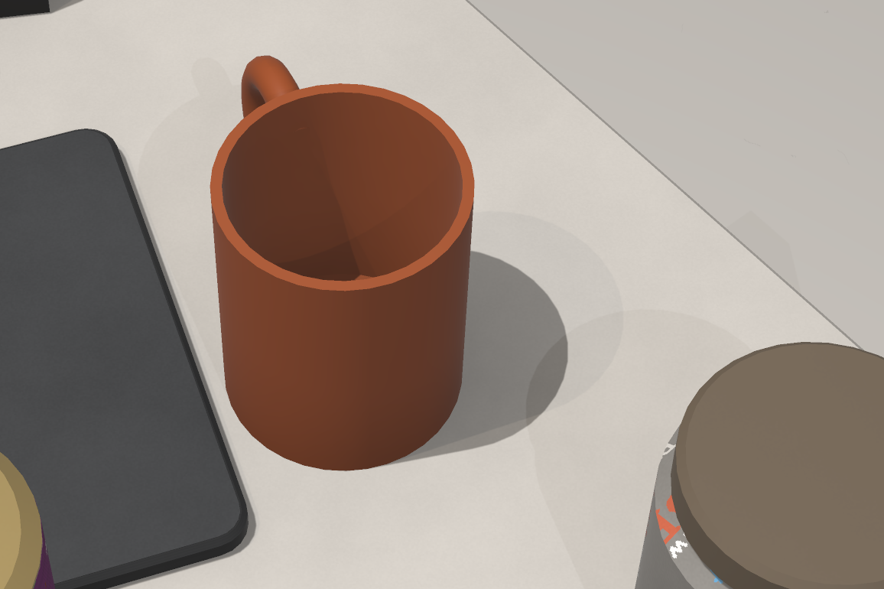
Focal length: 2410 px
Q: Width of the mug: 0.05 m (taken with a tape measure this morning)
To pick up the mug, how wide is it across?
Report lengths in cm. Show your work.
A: Real size = 5.0 cm (your figure)
There's nothing to calculate: the width is 5.0 cm.
